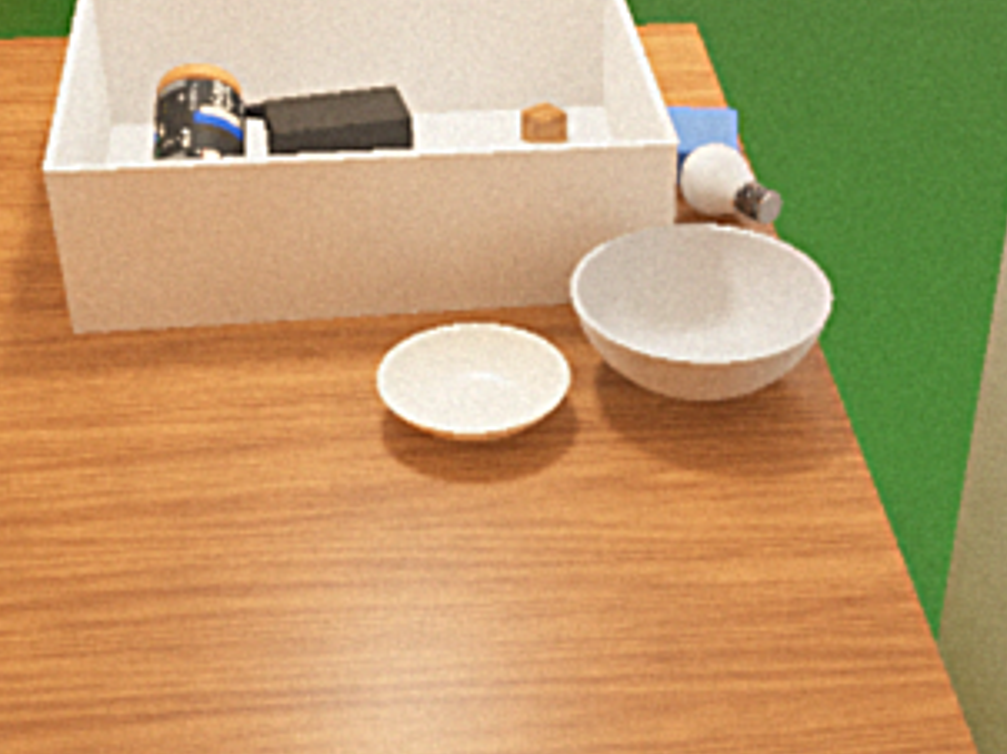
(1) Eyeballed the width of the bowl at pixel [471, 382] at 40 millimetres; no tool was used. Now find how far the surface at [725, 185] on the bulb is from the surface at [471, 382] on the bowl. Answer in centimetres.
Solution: 27.6 cm
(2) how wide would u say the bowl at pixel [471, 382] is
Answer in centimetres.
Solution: 11.7 cm
